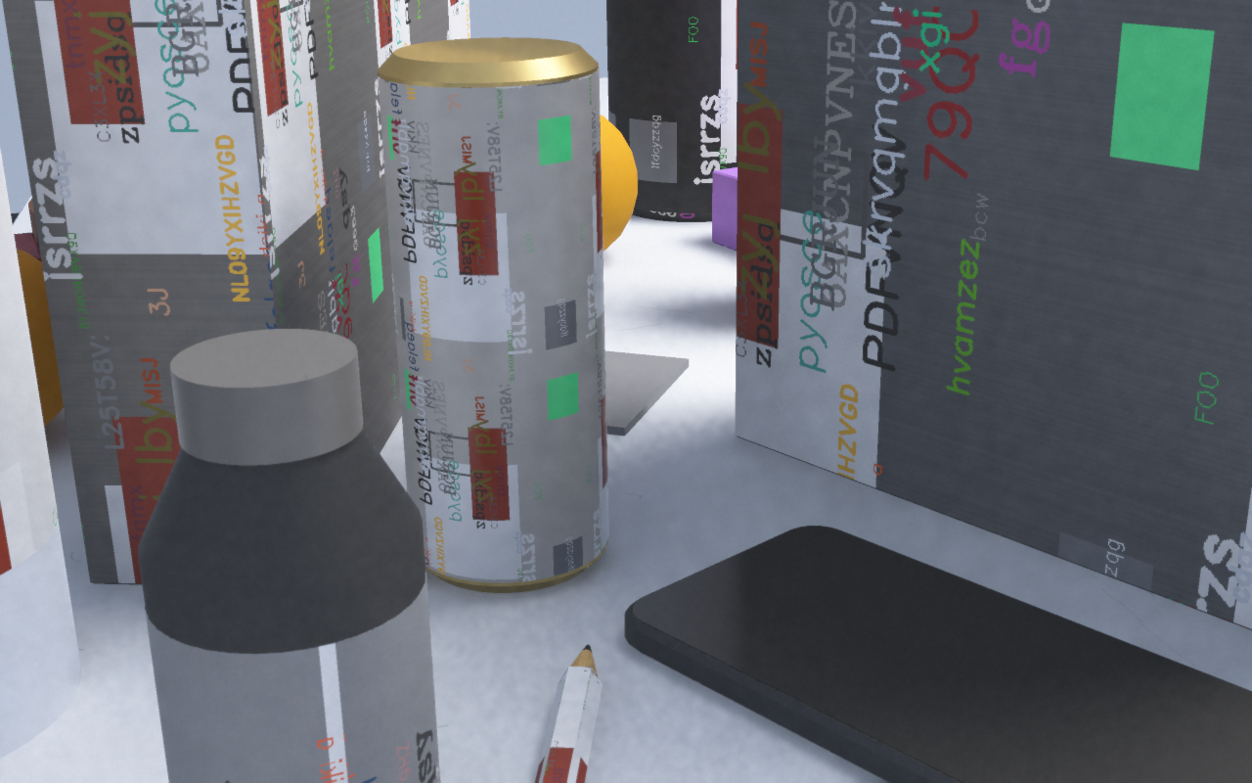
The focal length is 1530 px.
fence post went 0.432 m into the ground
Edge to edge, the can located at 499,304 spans 0.051 m.
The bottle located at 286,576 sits 0.241 m from the camera.
